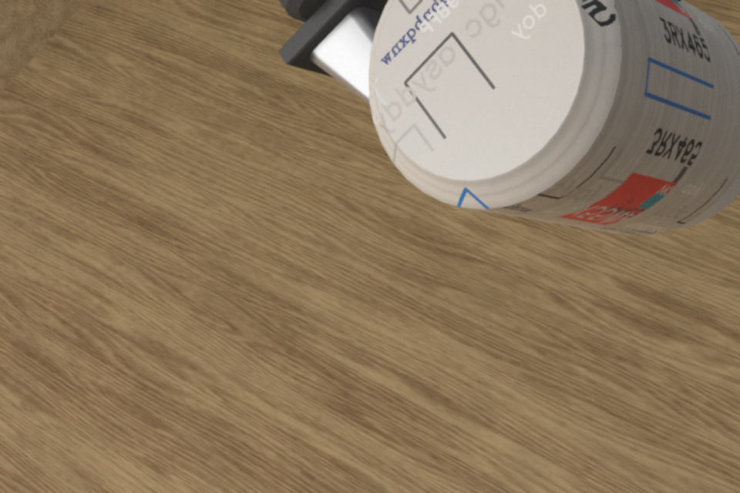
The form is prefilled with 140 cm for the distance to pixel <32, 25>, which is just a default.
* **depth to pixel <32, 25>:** 197.7 cm
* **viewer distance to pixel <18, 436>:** 158.4 cm
